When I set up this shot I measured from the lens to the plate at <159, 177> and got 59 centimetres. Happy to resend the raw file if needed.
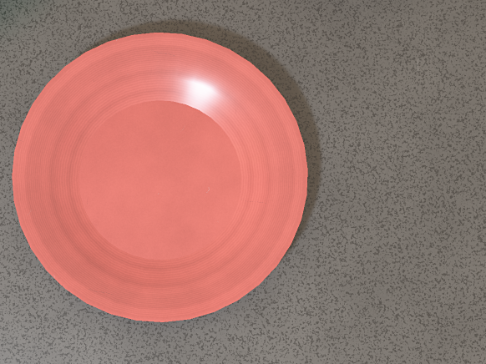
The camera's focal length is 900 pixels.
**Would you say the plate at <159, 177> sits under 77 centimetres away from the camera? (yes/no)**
Yes

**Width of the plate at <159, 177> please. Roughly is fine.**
About 19 centimetres

